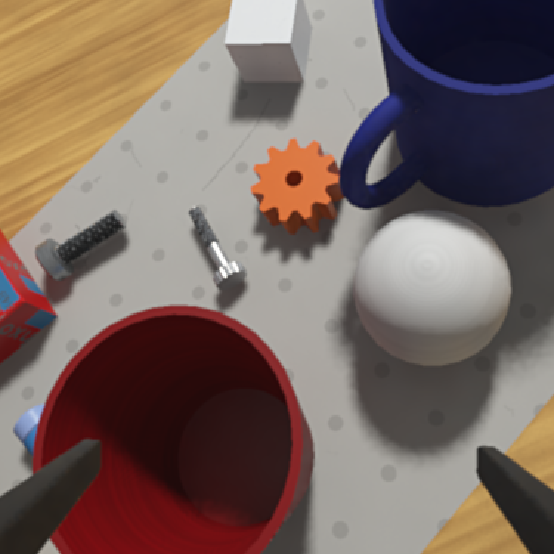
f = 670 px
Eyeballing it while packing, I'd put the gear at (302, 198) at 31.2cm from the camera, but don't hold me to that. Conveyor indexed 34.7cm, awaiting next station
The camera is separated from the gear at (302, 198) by 27.9cm.
